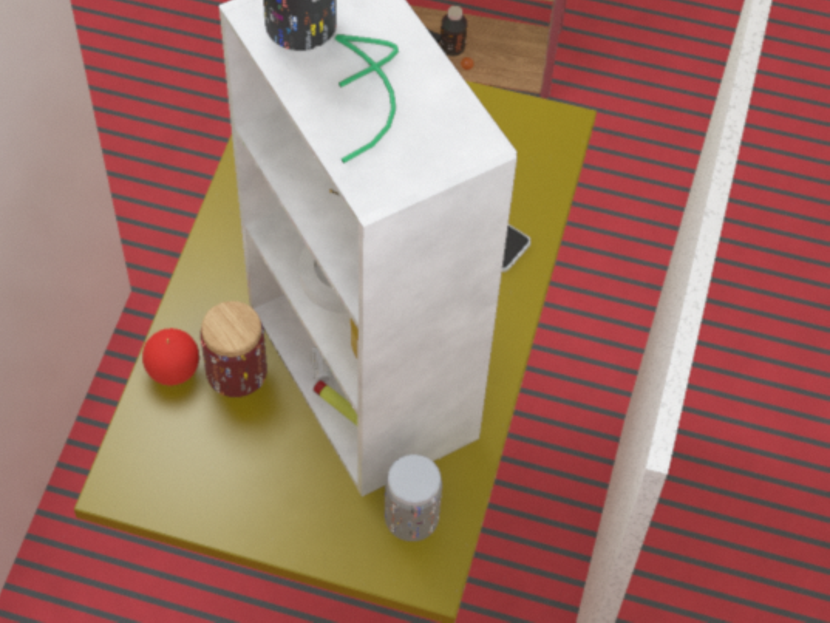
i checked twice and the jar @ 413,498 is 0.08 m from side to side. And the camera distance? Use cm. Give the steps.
Physical span ≈ 8.0 cm (as stated)
Edge pixels: (385, 497), (439, 497)
Span in pixels = 439 - 385 = 54 px
Focal length ≈ 1720 px
Depth = focal length × physical span / span in pixels = 1720 × 8.0 / 54 = 254.8 cm
